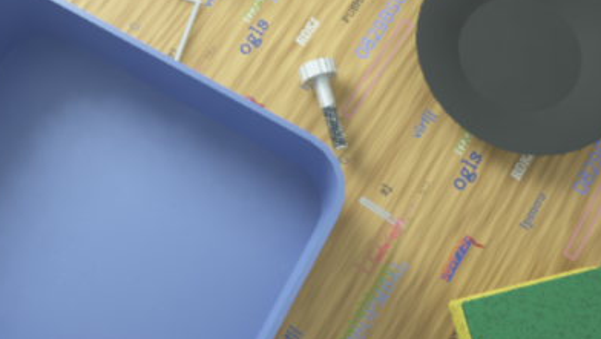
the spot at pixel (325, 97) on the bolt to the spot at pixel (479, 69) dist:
10.9 cm.
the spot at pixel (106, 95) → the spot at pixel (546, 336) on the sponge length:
30.3 cm.
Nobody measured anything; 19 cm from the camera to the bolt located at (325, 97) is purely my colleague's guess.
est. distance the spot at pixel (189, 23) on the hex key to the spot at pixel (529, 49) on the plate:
23 cm.
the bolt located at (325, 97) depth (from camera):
38.4 cm.
